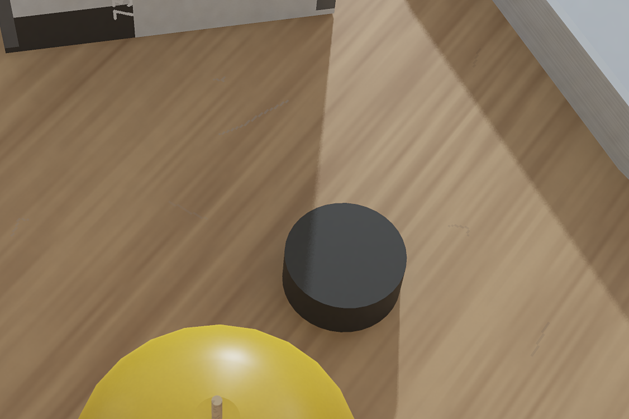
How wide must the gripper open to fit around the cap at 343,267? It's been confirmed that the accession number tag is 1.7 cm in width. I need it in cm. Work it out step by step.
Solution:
Depth ~ 39.0 cm
Edge pixels: (283, 259), (403, 275)
Size in pixels = sqrt((403 - 283)**2 + (275 - 259)**2) = 121 px
Focal length ~ 1280 px
Physical size = depth * size in pixels / focal length = 39.0 * 121 / 1280 = 3.7 cm
